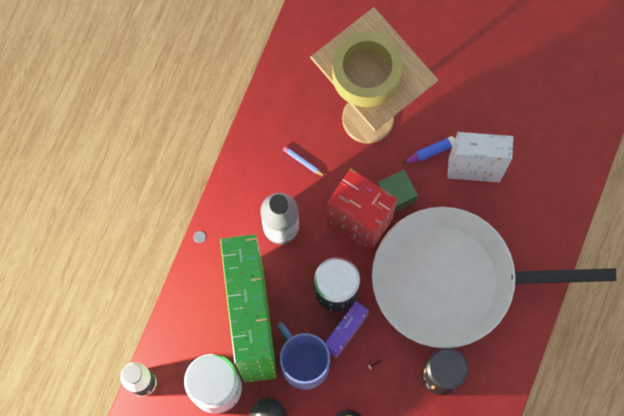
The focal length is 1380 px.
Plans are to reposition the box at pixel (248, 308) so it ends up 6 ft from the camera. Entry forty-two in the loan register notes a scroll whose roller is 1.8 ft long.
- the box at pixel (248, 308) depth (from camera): 6.8 ft.
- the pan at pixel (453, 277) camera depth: 7.7 ft.
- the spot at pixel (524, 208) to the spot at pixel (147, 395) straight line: 2.4 ft.
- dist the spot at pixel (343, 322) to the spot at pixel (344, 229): 0.5 ft.
